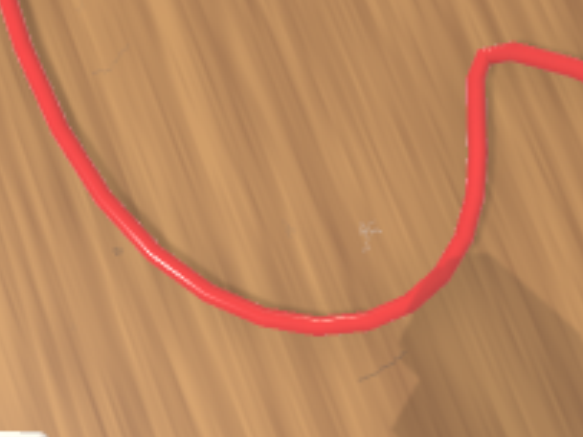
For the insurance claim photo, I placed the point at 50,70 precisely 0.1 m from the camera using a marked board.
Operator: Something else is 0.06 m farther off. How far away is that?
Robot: 0.16 m.
